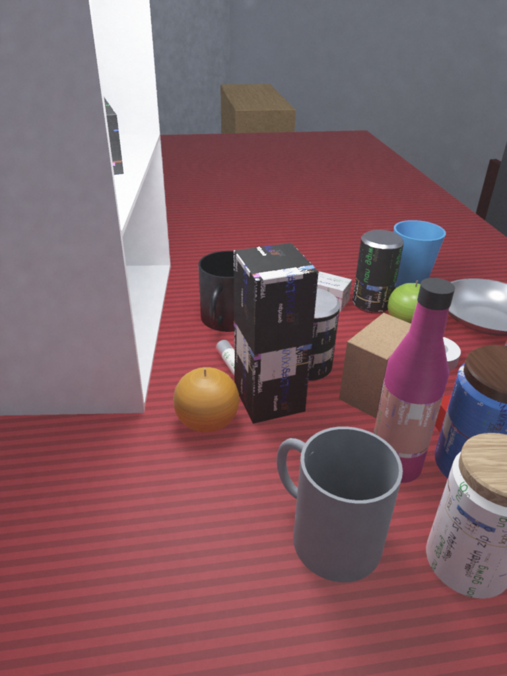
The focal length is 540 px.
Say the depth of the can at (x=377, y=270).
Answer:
833mm
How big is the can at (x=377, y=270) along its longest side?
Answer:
132mm
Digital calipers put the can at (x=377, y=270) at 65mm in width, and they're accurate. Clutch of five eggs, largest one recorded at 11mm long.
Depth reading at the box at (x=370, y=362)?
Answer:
640mm
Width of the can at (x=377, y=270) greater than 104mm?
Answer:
No
